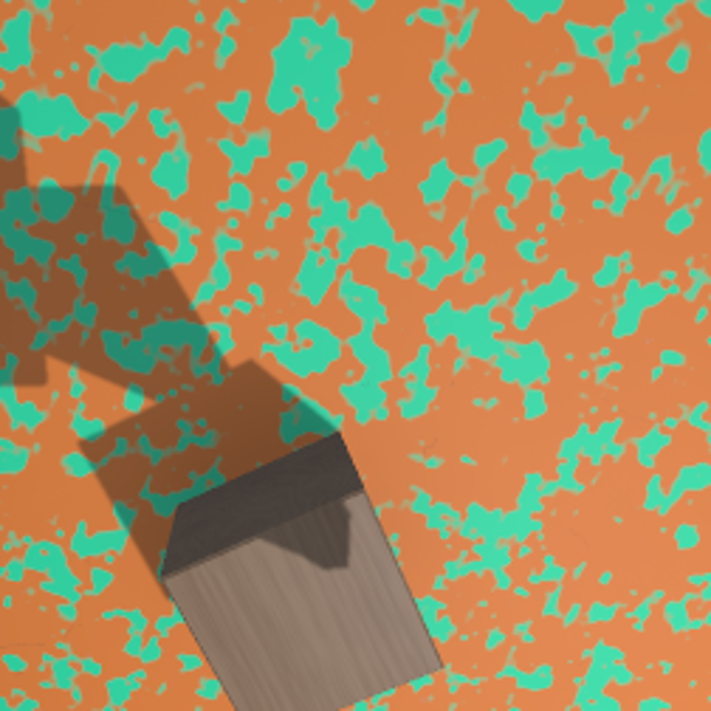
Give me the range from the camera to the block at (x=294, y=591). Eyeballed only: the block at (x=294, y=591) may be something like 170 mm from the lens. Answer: 182 mm
